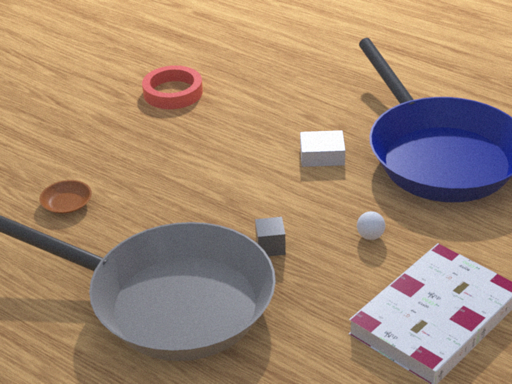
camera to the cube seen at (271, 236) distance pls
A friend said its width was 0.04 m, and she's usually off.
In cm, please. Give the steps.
Real size ≈ 3.9 cm
Edge pixels: (256, 238), (285, 235)
Apparent size = √((285 − 256)² + (238 − 235)²) = 29 px
Focal length ≈ 1020 px
Depth = focal length × real size / apparent size = 1020 × 3.9 / 29 = 137.2 cm
